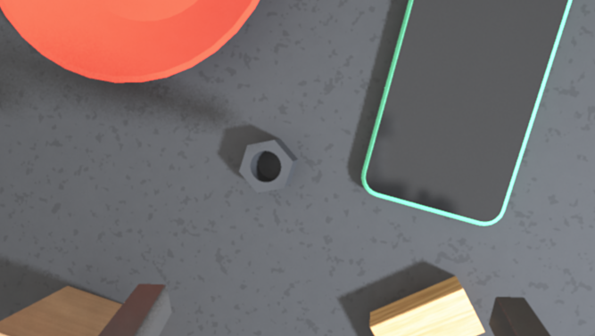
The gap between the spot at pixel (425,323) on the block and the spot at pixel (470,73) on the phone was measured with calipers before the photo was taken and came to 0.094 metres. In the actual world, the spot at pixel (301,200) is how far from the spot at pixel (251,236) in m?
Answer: I get 0.027 metres.
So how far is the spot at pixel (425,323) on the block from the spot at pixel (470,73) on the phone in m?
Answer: 0.094 metres
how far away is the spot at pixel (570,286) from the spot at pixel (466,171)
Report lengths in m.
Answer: Straight line: 0.061 metres.
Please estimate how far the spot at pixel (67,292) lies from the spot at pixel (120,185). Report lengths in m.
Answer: It comes to 0.054 metres.
